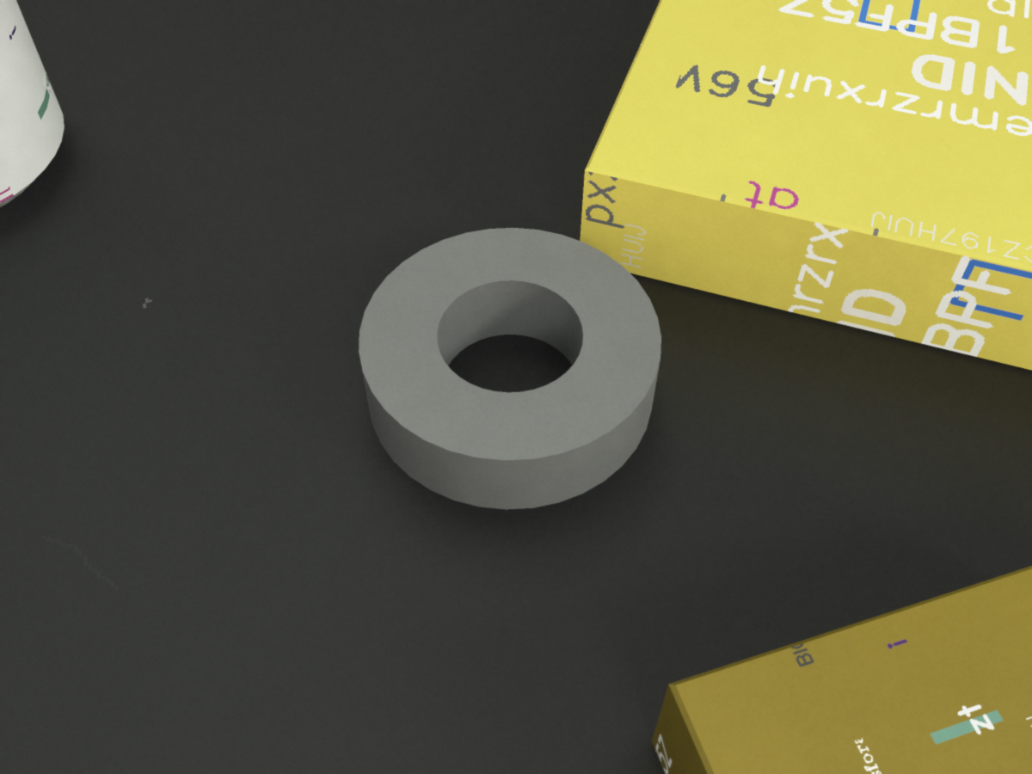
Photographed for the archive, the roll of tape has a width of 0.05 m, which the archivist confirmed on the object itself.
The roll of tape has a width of 0.05 m.
